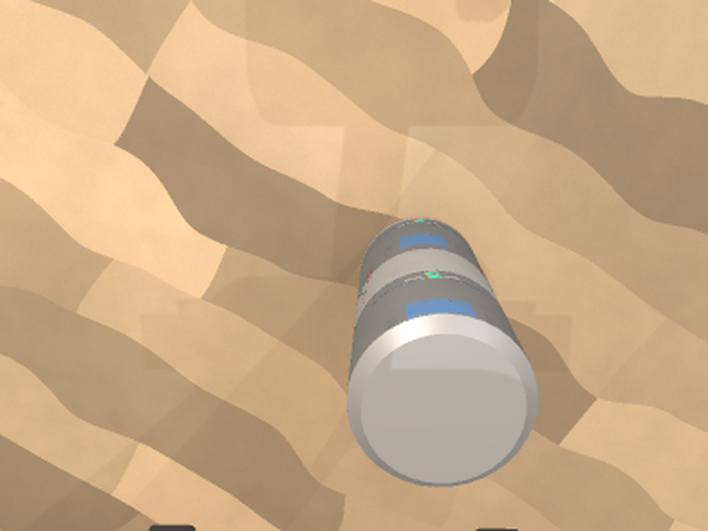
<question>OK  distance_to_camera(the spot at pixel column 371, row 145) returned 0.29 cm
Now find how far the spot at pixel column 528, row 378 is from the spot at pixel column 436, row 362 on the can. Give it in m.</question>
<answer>About 0.026 m</answer>
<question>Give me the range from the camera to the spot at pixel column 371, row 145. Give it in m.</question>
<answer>Roughly 0.293 m. The 0.29 cm figure must have the wrong number or unit.</answer>
